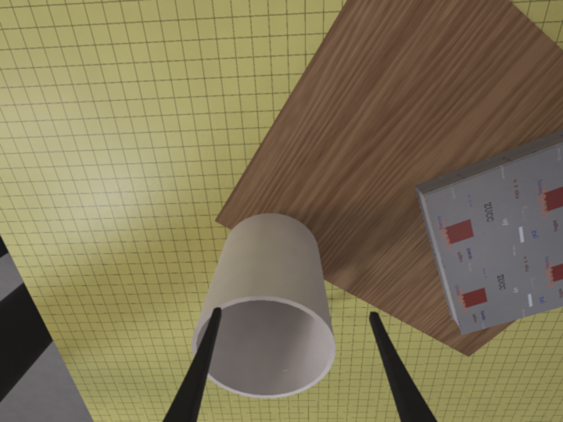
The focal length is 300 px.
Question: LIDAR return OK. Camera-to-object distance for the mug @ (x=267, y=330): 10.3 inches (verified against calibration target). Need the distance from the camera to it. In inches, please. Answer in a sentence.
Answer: It's 10.3 inches, as stated.

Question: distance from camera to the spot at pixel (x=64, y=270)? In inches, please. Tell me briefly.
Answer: Depth: 11.9 inches.

